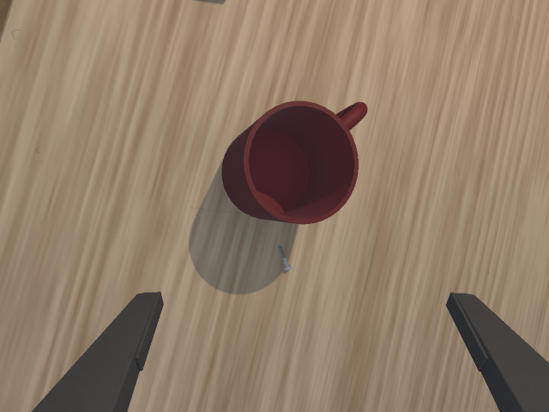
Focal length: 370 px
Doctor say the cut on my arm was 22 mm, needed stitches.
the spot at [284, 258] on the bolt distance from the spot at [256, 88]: 135 mm
